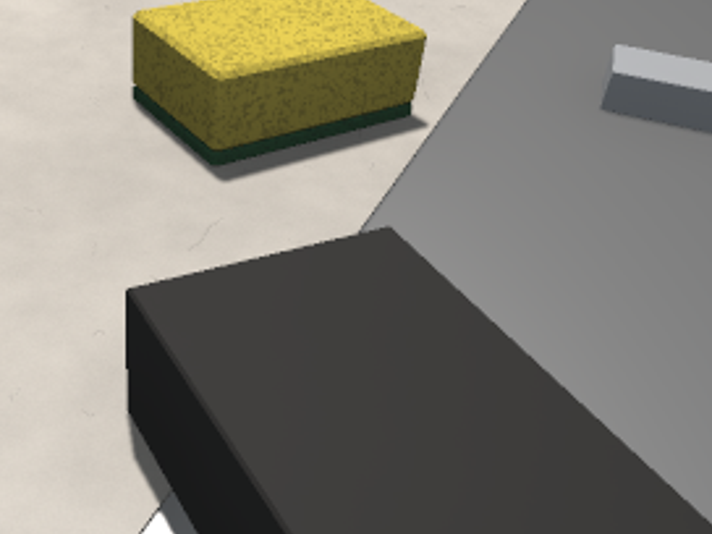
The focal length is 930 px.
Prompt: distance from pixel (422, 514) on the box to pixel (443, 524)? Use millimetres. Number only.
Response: 4

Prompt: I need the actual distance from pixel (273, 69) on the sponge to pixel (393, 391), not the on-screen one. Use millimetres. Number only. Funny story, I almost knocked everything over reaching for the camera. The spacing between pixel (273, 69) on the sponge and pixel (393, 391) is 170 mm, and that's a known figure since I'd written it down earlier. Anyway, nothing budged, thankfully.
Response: 170

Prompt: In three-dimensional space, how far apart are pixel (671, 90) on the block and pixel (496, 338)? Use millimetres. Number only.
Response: 242

